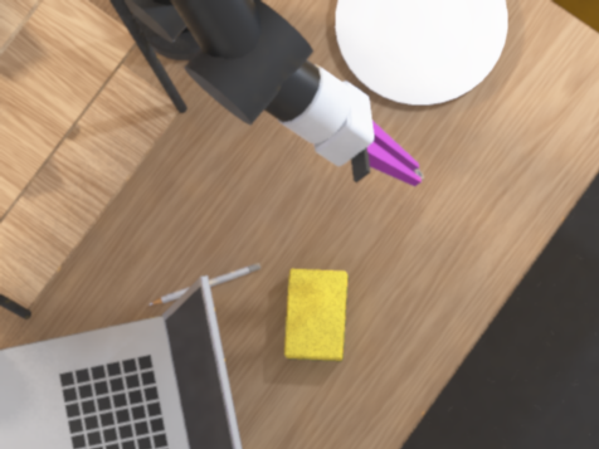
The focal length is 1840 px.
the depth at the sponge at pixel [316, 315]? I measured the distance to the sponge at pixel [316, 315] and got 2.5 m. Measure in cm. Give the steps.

Depth ≈ 250.0 cm, as given
Answer: 250.0 cm
